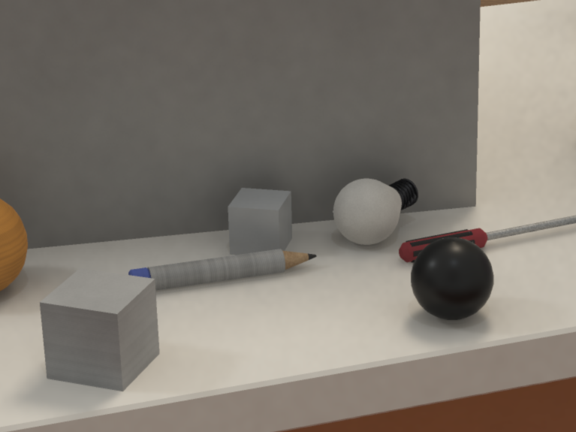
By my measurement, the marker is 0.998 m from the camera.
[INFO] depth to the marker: 0.998 m
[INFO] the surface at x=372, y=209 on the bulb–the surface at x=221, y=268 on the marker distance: 0.105 m
